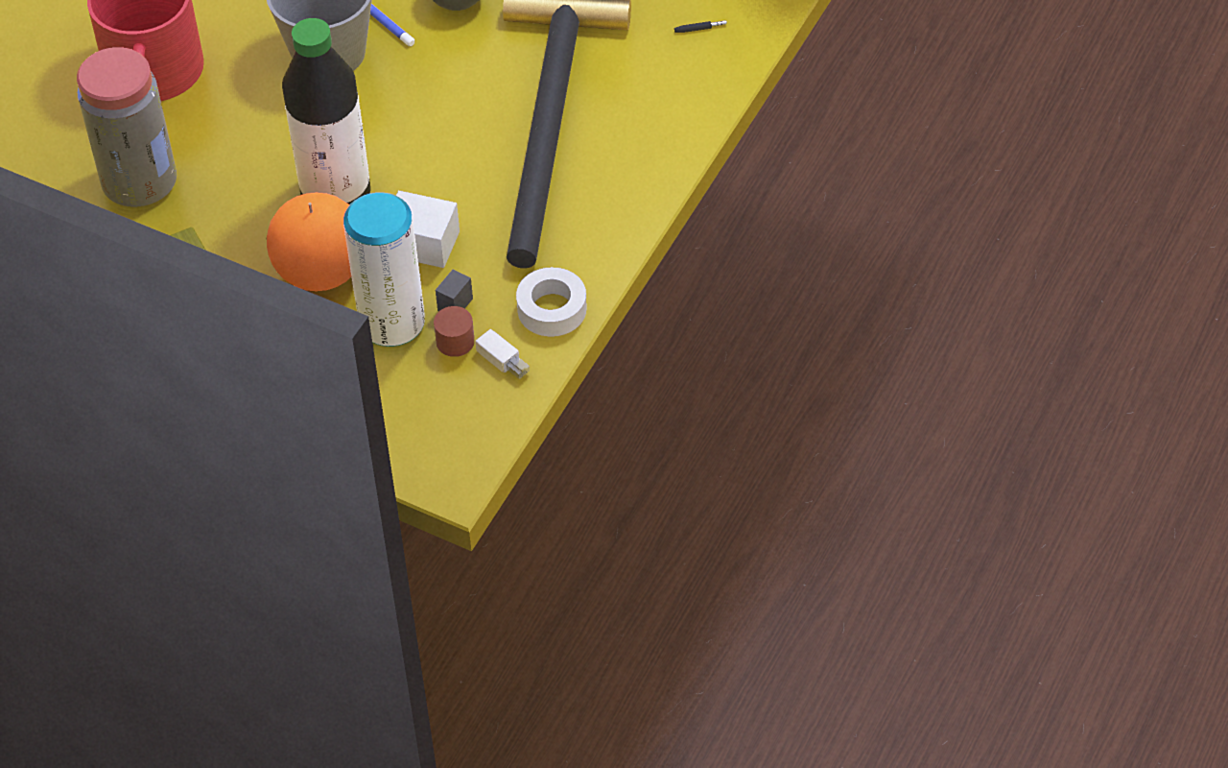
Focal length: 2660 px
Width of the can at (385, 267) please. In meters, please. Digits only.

0.05

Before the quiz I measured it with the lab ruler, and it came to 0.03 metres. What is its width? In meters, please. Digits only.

0.03

